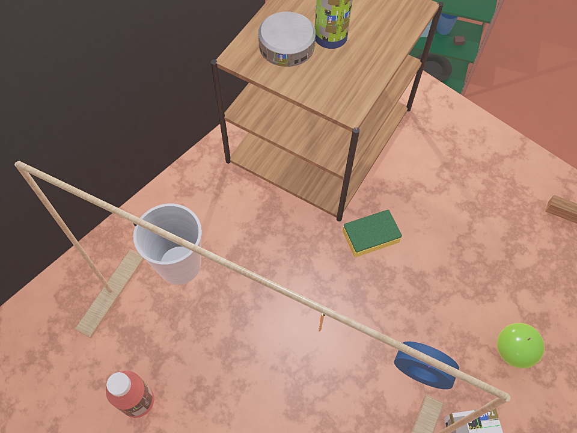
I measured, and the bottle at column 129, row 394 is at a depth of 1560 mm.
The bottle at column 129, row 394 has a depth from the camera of 1560 mm.
